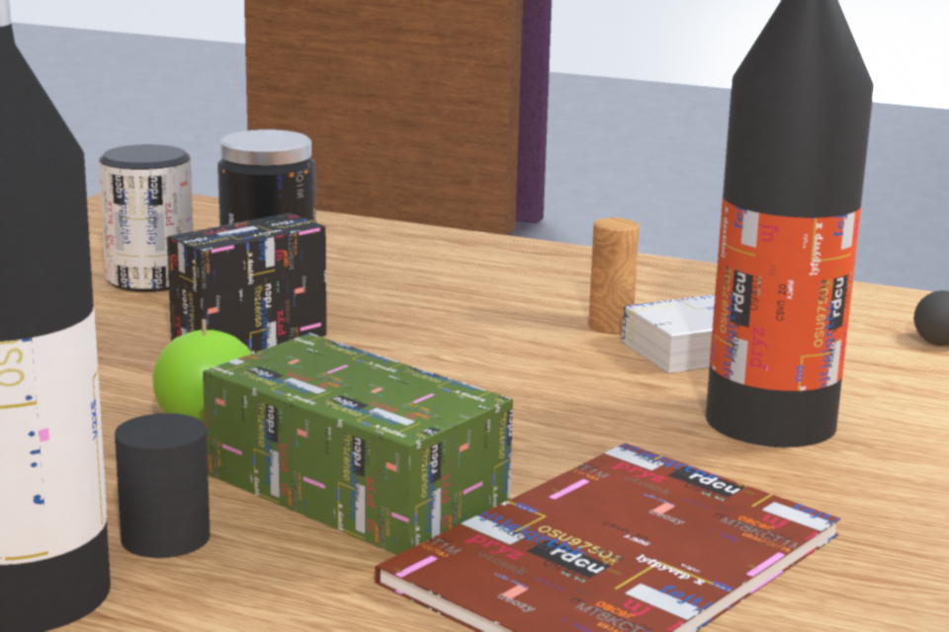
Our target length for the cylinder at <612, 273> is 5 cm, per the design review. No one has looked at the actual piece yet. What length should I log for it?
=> 9 cm
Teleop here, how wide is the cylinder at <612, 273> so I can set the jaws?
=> 3 cm
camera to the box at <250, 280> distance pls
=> 112 cm
